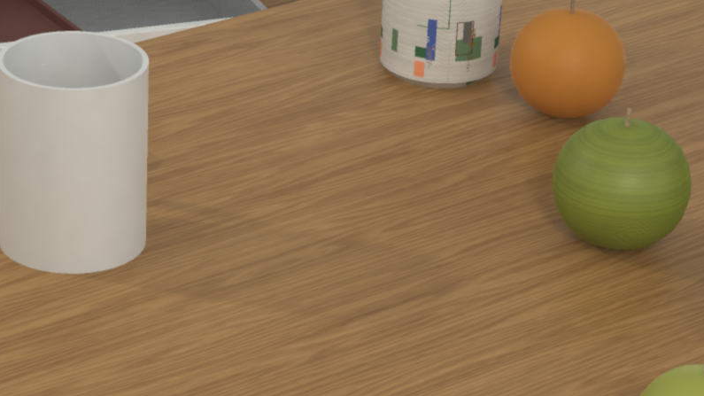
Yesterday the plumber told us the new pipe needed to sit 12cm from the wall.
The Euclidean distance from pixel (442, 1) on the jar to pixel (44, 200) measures 35cm.
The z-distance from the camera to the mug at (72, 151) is 151cm.
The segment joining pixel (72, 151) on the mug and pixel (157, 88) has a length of 27cm.
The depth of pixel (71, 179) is 152cm.
